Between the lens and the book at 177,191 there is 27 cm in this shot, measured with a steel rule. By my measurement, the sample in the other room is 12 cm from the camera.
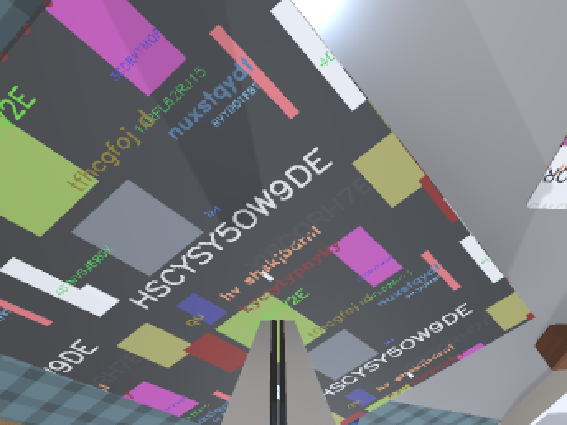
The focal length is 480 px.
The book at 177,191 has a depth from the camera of 27 cm.
